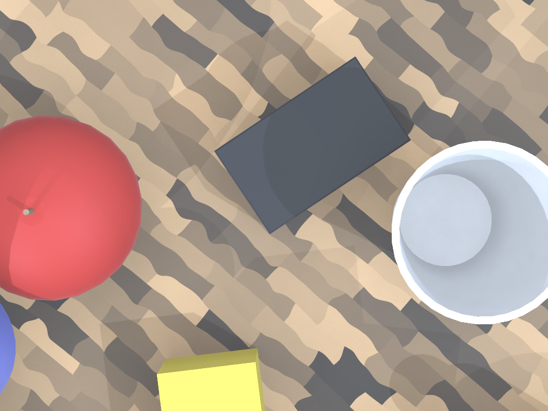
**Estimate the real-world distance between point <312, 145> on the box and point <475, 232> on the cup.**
approximately 99 millimeters

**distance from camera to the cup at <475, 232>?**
approximately 578 millimeters

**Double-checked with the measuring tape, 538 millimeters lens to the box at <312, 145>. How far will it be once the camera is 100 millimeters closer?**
438 millimeters

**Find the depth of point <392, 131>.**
approximately 538 millimeters

